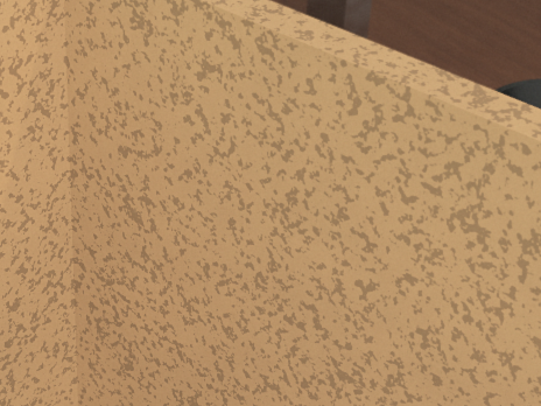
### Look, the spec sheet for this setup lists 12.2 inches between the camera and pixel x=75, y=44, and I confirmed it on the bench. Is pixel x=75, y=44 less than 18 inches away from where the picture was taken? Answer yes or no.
yes

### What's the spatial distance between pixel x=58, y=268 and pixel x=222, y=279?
2.3 inches

